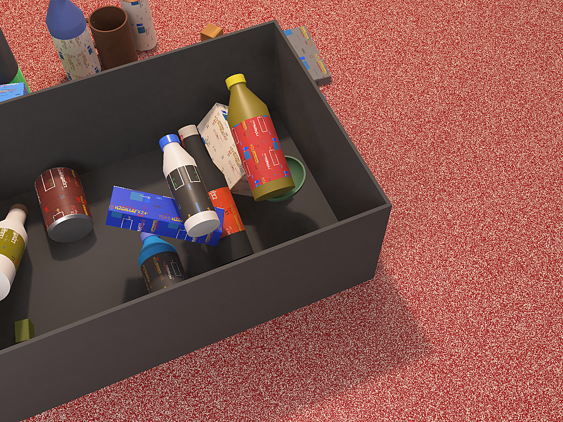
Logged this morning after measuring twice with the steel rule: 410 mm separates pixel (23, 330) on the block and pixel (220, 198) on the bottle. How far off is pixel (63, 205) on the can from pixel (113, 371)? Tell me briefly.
Straight line: 329 mm.
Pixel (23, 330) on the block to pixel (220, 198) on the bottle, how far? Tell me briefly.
Straight line: 410 mm.
